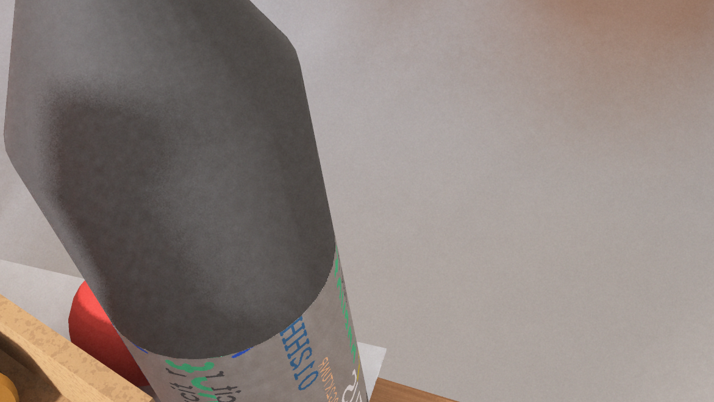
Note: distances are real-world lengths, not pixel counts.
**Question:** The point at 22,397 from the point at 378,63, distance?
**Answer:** 1257 mm

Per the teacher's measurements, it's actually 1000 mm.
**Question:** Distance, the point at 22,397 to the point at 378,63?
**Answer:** 1000 mm

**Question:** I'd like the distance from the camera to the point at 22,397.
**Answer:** 334 mm

